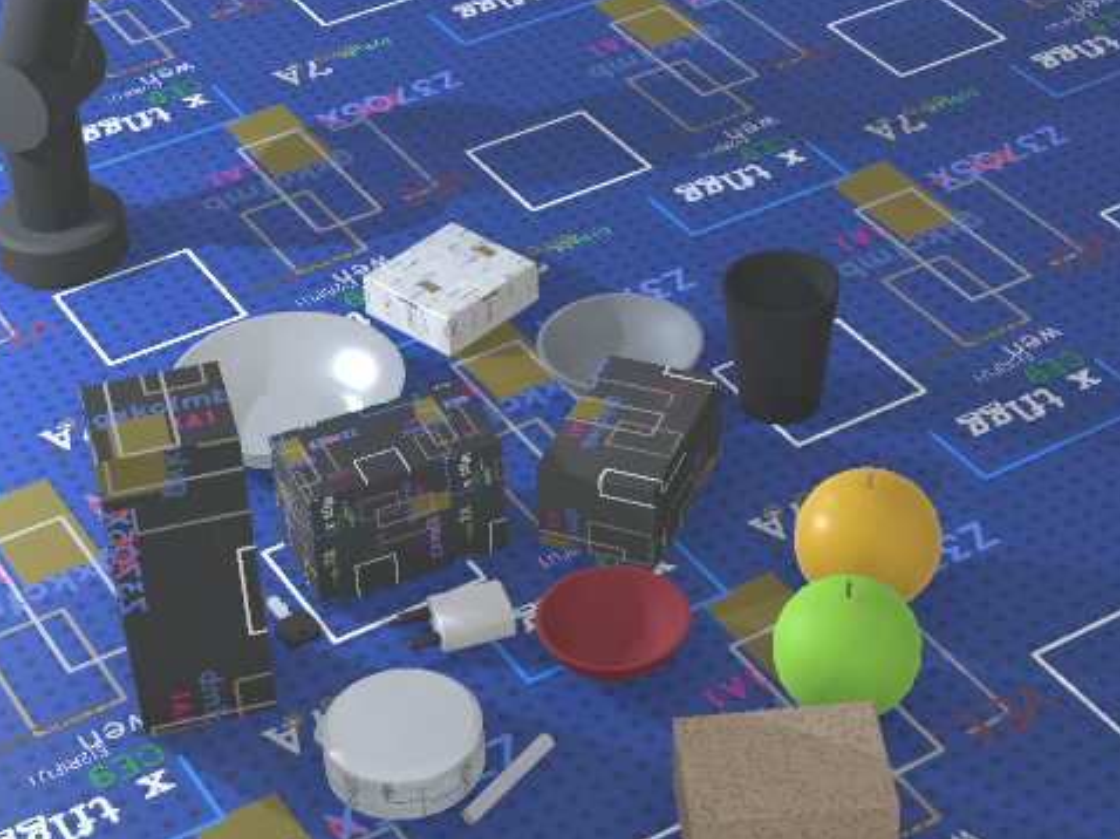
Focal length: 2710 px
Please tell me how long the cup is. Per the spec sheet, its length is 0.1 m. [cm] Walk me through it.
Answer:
True size ~ 10.0 cm (from the question)
So the length is 10.0 cm.
